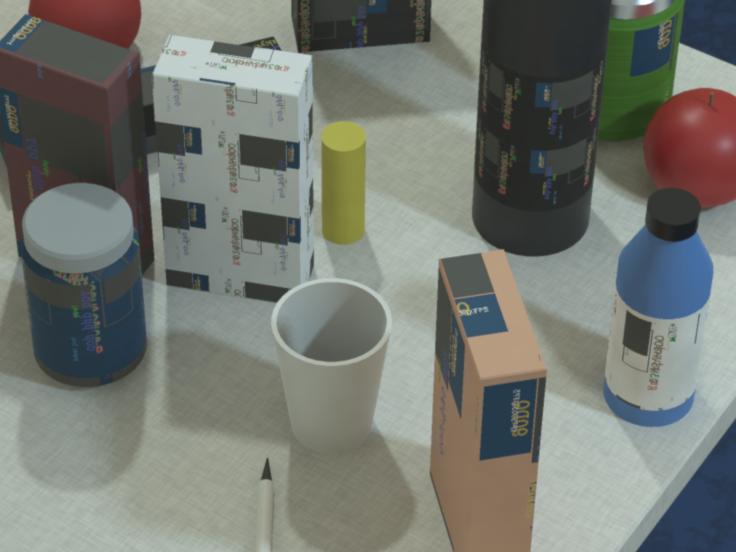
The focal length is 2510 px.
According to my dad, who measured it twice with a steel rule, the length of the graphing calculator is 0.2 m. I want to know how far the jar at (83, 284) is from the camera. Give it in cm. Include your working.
Real size ≈ 12.5 cm
Opposite edges: (74, 183), (91, 386)
Size in the image = √((91 − 74)² + (386 − 183)²) = 204 px
Depth = focal length × real size / size in the image = 2510 × 12.5 / 204 = 153.8 cm
